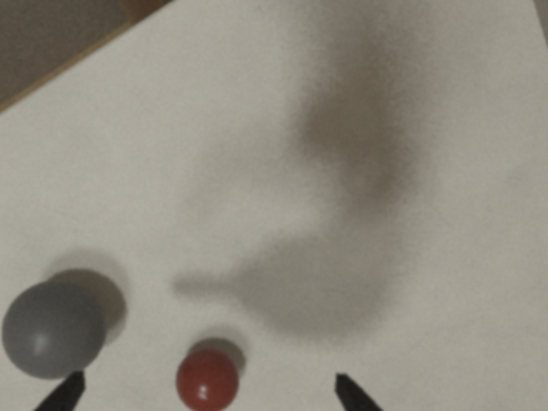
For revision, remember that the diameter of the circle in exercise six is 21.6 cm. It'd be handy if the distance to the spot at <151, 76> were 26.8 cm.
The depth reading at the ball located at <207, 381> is 21.3 cm.
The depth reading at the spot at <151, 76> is 22.4 cm.
